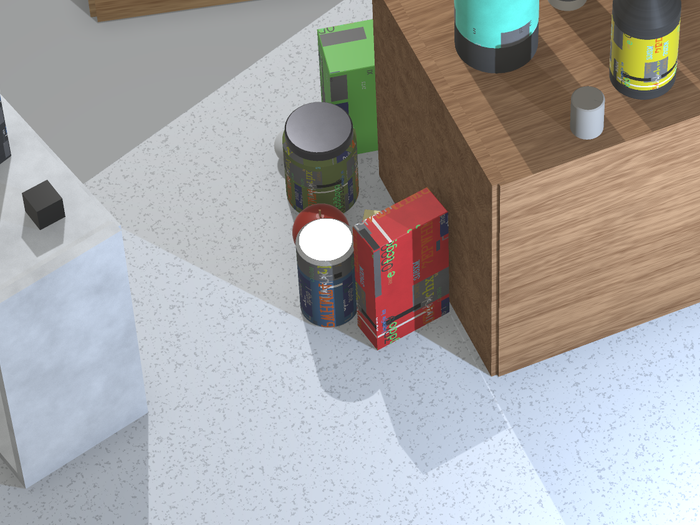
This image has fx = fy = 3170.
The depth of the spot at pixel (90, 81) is 4.78 metres.
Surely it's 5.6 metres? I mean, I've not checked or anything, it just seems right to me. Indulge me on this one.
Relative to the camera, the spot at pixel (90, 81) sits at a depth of 4.78 metres.
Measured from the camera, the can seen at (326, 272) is 3.45 metres away.
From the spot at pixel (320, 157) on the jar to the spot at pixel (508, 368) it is 0.32 metres.
